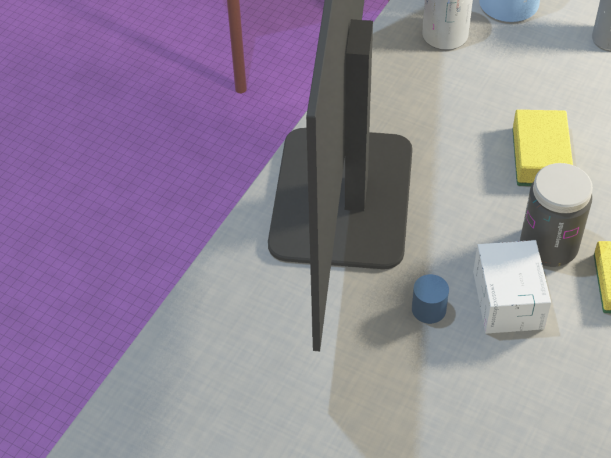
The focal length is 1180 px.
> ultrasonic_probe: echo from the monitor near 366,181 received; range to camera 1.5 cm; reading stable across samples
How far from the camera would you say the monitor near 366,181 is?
Roughly 1.49 meters. The 1.5 cm figure must have the wrong number or unit.
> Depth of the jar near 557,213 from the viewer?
Roughly 1.36 meters.
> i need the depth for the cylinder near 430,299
It's about 1.37 meters away.
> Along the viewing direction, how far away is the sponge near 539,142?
1.52 meters.
